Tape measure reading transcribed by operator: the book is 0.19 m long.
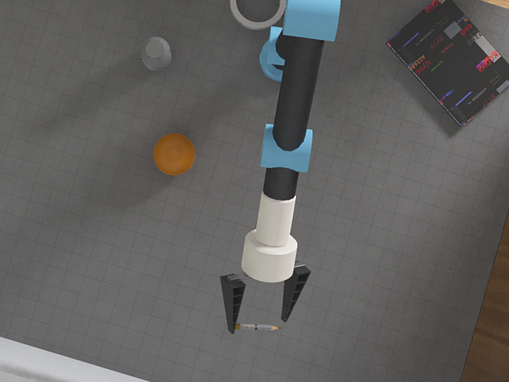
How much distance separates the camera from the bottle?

2.31 m

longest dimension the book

0.19 m

